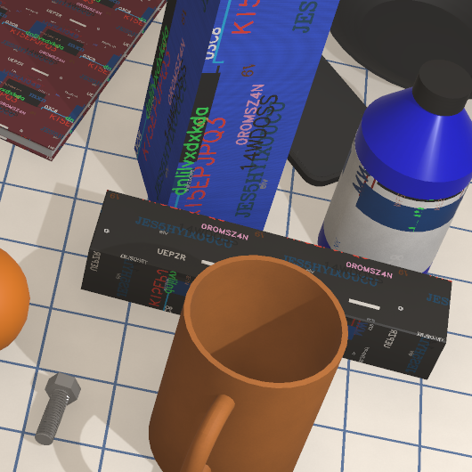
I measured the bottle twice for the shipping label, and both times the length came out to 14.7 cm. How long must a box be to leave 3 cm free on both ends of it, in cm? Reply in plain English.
That comes to 20.7 cm.

